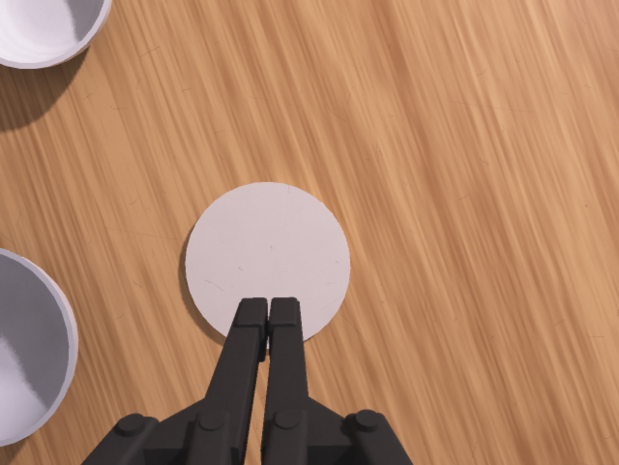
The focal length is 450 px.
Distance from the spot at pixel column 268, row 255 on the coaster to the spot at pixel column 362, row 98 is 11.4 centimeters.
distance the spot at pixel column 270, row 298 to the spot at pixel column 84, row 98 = 17.9 centimeters
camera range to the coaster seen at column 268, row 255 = 28.4 centimeters
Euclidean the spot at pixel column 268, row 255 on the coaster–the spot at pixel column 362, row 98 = 11.4 centimeters
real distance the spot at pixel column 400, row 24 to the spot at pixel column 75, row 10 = 20.7 centimeters
